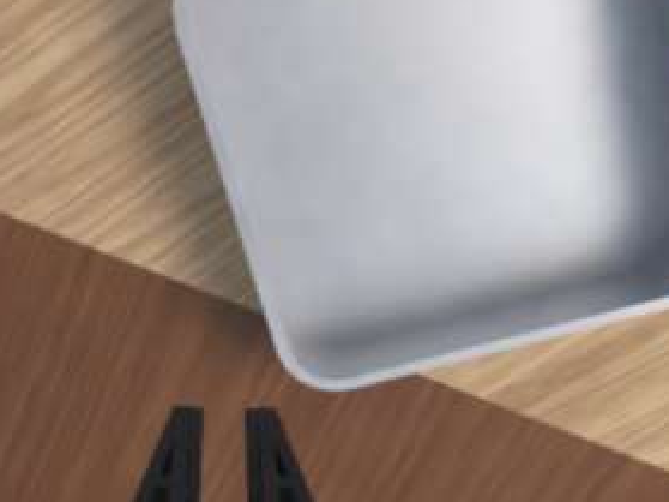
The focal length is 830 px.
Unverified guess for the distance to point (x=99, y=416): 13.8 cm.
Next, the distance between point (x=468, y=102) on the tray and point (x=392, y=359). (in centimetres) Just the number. 7.5
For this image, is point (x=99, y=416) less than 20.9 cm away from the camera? No
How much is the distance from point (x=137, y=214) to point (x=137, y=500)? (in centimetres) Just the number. 12
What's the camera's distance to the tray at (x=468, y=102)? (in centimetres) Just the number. 23.2
